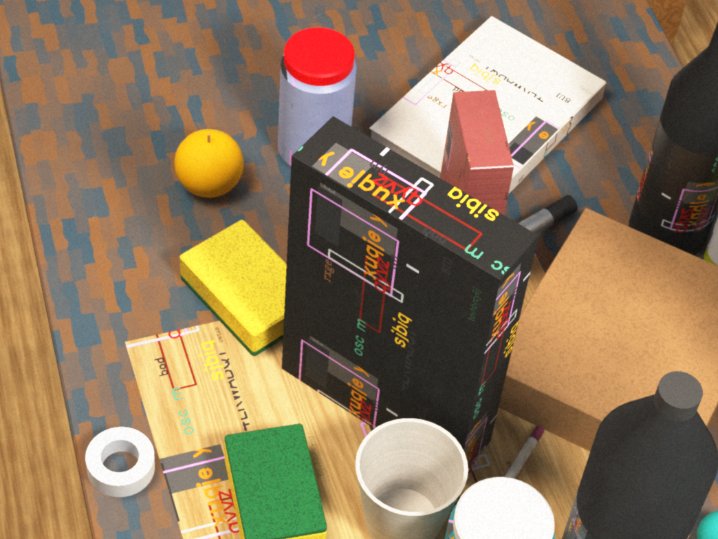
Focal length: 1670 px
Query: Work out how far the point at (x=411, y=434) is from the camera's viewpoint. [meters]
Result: roughly 1.4 metres
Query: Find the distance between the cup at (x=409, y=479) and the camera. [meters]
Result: roughly 1.4 metres
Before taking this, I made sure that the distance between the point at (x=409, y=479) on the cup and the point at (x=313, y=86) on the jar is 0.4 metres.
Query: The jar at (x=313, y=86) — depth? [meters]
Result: roughly 1.6 metres
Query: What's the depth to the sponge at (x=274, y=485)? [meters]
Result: roughly 1.5 metres
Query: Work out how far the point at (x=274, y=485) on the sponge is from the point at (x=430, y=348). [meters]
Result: roughly 0.2 metres
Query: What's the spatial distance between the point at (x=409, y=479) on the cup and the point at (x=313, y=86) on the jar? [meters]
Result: 0.4 metres
